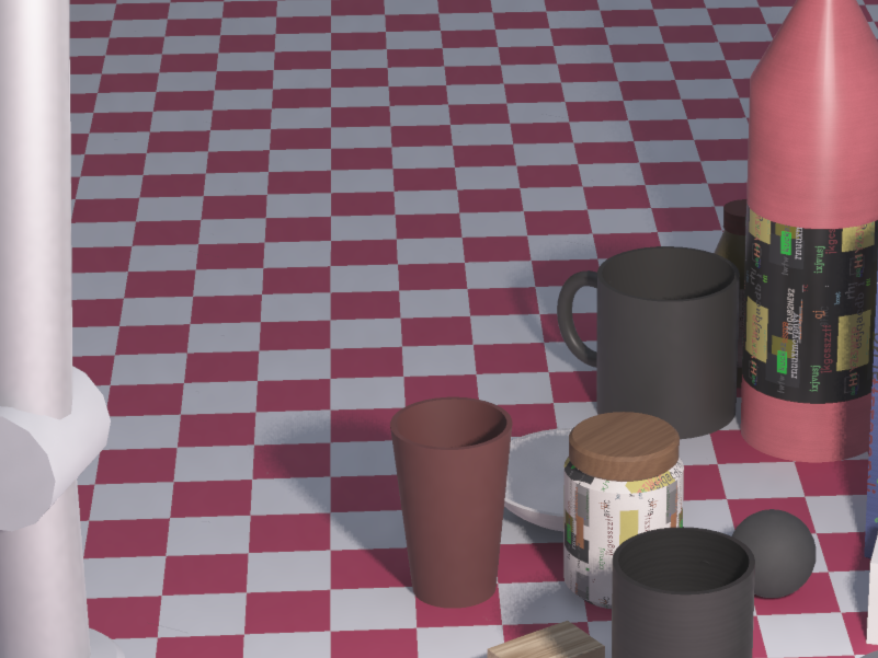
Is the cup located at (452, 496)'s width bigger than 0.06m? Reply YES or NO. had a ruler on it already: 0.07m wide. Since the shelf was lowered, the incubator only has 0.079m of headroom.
YES
